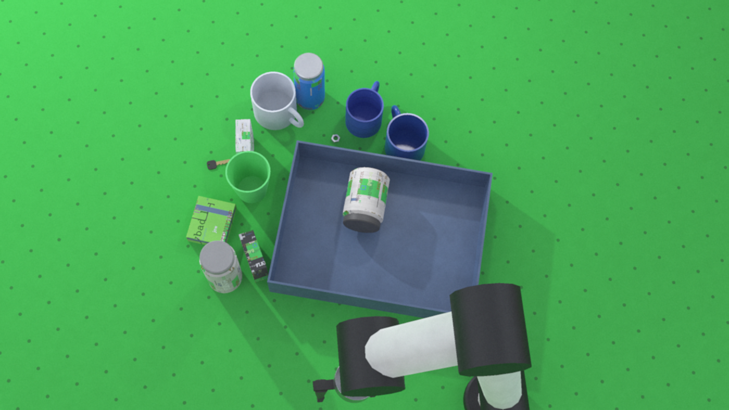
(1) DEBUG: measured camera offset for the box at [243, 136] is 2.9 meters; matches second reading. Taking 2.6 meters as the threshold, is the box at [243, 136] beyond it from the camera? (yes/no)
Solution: yes
